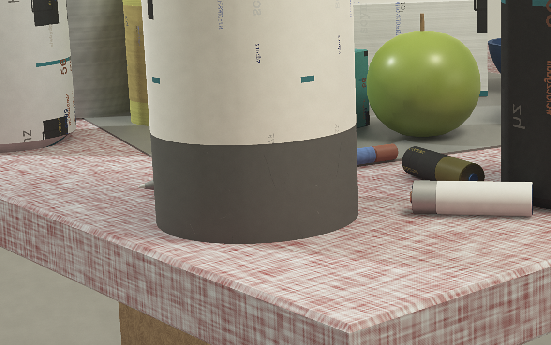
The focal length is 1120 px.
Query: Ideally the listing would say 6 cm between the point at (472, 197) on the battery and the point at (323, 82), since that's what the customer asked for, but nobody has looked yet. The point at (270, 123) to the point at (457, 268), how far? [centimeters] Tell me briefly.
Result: Around 9 cm.
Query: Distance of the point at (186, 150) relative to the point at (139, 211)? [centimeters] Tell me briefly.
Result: That's roughly 7 cm.
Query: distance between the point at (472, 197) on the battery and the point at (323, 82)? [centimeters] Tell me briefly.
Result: approx 8 cm
